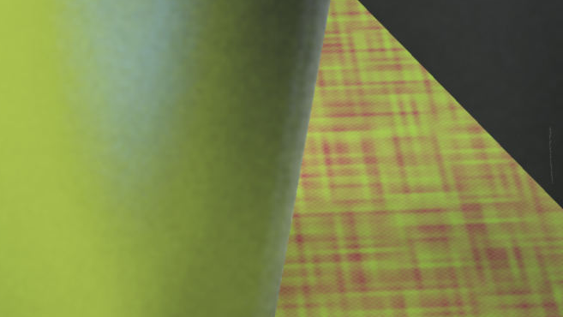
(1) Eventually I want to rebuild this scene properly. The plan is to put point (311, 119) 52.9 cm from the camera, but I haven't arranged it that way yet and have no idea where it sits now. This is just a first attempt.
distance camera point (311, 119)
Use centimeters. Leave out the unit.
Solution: 39.9
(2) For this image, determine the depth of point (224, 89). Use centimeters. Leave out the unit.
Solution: 29.2
